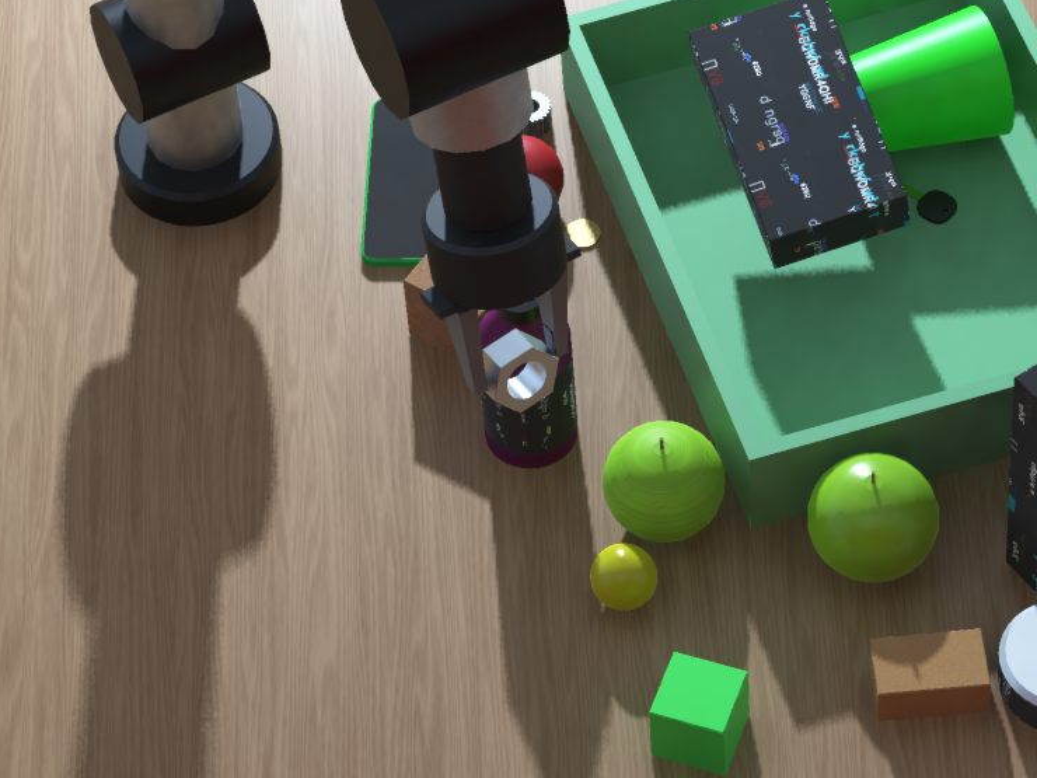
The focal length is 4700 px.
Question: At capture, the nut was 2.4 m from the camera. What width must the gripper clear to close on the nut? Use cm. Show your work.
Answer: Distance ≈ 240.0 cm (given)
Endpoints: (489, 389), (550, 349)
Apparent size = √((550 - 489)² + (389 - 349)²) = 73 px
Physical size = distance · apparent size / focal length = 240.0 · 73 / 4700 = 3.7 cm
